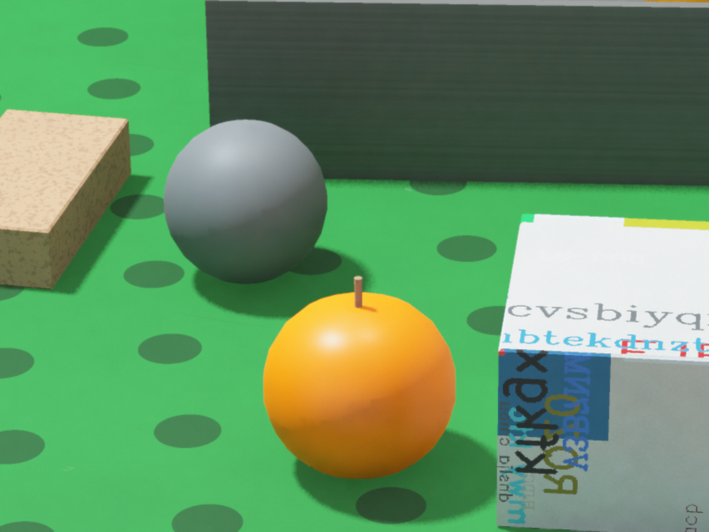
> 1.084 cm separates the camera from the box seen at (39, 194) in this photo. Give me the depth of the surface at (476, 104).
1.132 m
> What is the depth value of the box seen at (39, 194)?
1.084 cm can't be right. It looks like about 1.084 m.
